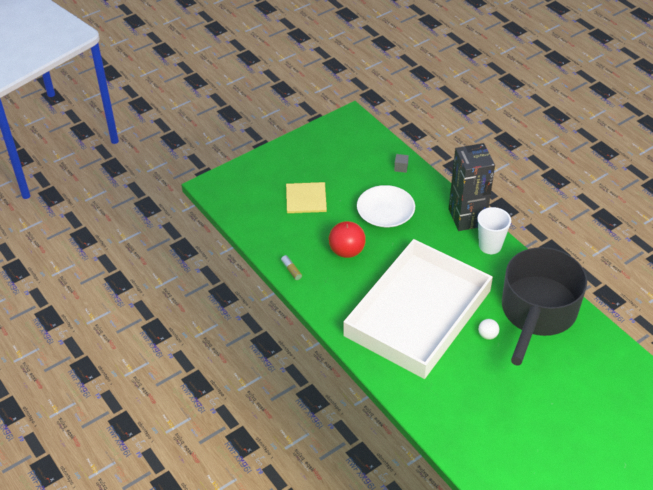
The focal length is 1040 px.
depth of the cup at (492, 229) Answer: 237 cm.
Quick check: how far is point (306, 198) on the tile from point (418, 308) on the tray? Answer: 42 cm.
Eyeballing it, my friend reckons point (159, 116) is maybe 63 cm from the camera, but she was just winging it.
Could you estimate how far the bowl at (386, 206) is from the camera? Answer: 246 cm.
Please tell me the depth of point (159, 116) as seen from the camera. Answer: 380 cm.
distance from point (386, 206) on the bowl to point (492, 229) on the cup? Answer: 26 cm.
